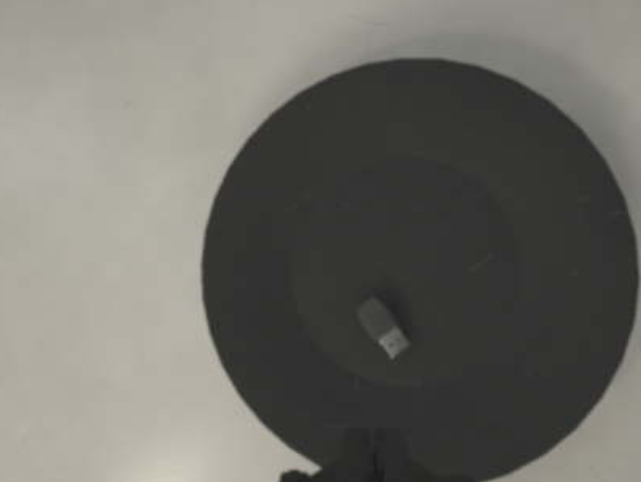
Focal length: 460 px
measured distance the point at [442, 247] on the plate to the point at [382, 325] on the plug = 5.3 cm
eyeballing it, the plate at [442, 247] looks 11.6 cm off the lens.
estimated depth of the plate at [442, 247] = 24.6 cm
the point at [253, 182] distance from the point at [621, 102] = 19.8 cm
